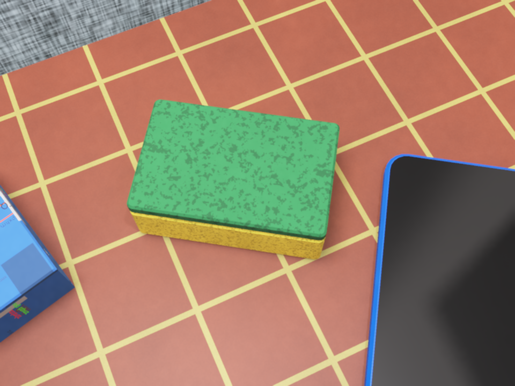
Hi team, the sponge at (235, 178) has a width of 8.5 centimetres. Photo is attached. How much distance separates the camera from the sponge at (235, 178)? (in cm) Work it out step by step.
Physical span ≈ 8.5 cm, as given
Edges: (138, 162), (331, 192)
Apparent span = √((331 − 138)² + (192 − 162)²) = 195 px
Focal length ≈ 620 px
Distance = focal length × physical span ÷ apparent span = 620 × 8.5 ÷ 195 = 27.0 cm
